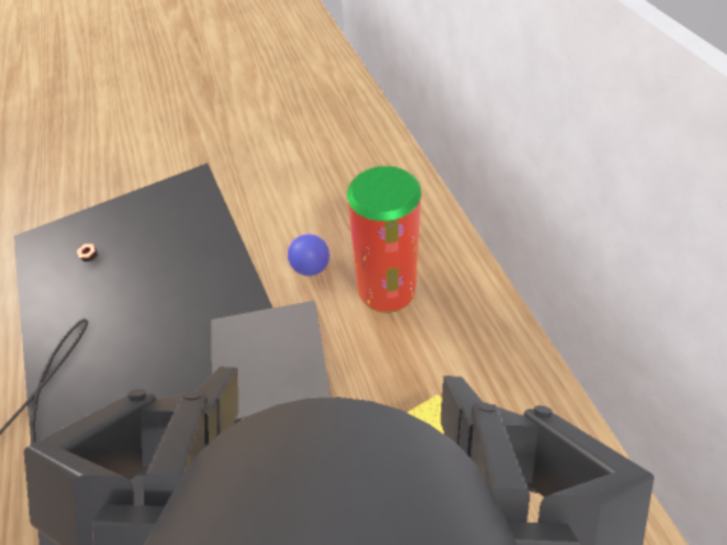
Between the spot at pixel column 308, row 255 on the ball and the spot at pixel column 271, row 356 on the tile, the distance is 9.5 cm.
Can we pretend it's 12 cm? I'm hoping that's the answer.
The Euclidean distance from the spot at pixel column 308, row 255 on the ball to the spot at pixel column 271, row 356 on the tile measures 9.5 cm.
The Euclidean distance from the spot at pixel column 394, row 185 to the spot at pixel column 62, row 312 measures 34.6 cm.
